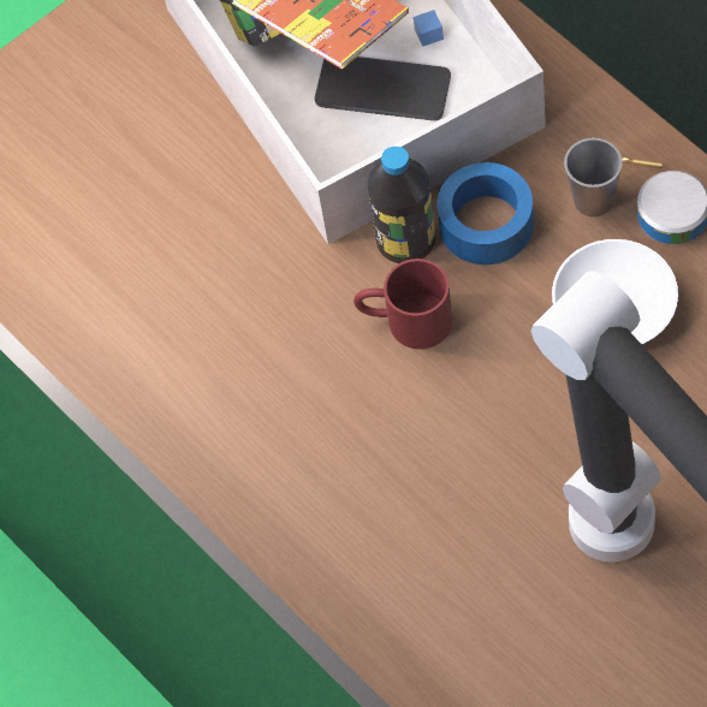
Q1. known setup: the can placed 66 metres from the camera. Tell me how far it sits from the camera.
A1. 66 metres can't be right. It looks like about 2.96 metres.

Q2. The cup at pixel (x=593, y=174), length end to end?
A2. around 0.09 metres

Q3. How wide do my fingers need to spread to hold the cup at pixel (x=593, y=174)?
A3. around 0.06 metres

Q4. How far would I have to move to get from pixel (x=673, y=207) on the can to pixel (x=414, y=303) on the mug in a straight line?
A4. around 0.32 metres

